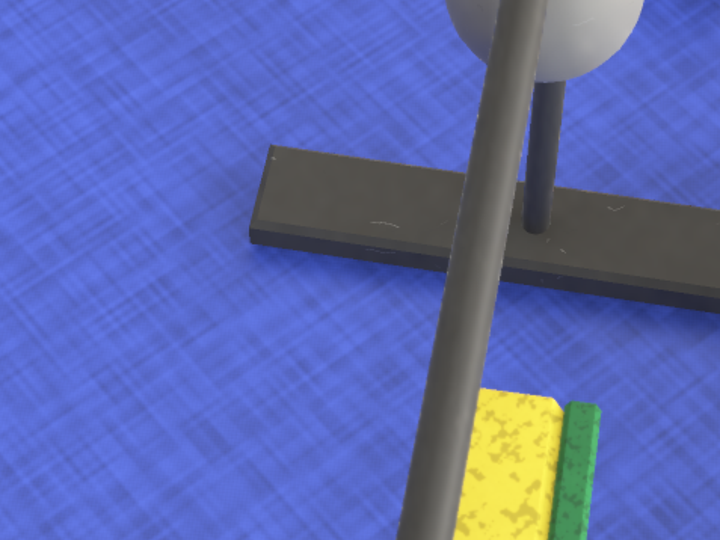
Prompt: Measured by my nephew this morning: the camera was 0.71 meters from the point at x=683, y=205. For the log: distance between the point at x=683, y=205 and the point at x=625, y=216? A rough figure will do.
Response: 0.02 meters.

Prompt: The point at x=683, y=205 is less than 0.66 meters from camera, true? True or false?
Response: False.

